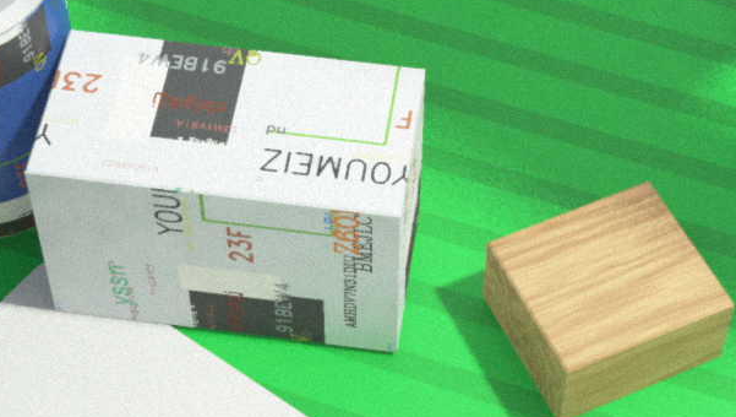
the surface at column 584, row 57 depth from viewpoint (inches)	30
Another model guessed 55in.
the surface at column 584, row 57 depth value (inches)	30
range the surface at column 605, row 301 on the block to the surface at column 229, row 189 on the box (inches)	5
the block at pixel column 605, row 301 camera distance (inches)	25
